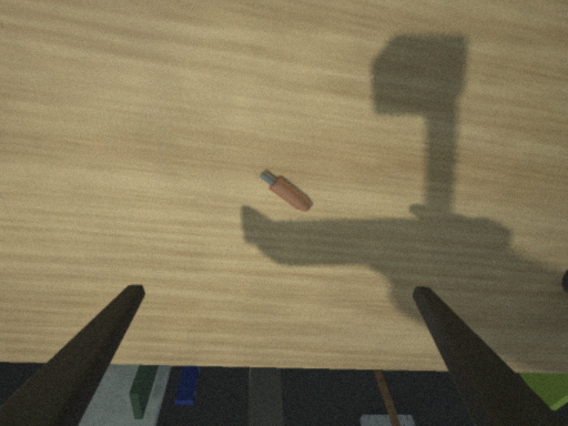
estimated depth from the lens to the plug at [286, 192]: 19 cm.
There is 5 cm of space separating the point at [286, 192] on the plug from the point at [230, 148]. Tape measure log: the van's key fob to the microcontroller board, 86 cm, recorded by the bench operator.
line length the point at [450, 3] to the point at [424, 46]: 2 cm.
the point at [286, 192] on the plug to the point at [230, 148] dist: 5 cm.
